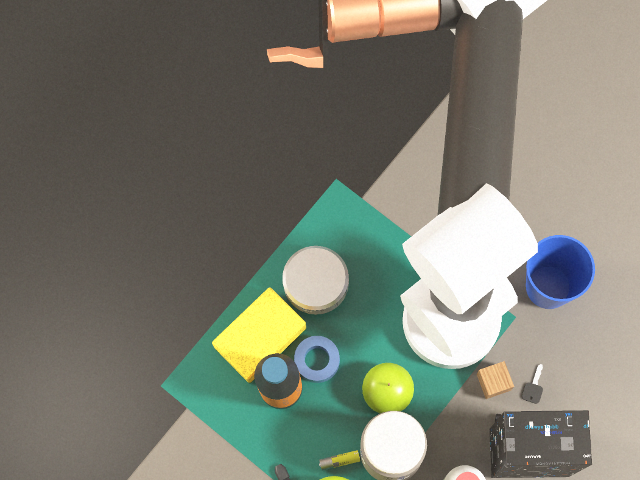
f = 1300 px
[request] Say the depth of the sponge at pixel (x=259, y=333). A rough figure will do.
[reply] 165 centimetres.
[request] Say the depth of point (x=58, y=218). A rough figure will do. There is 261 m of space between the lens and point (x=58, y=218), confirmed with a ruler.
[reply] 261 m can't be right. It looks like about 261 centimetres.
